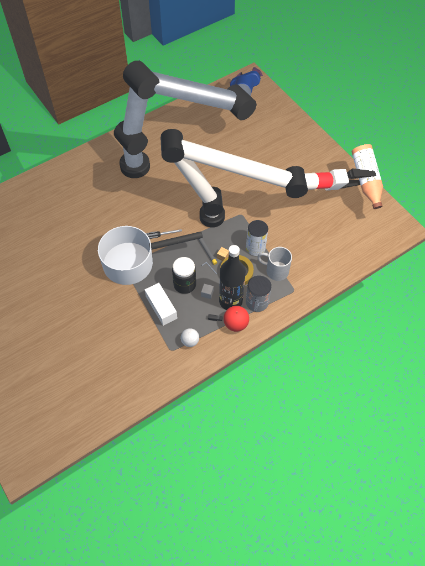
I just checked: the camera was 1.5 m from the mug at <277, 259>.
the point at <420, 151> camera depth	2.55 m.
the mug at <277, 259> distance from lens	1.5 m.
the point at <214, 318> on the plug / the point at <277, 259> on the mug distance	0.22 m.
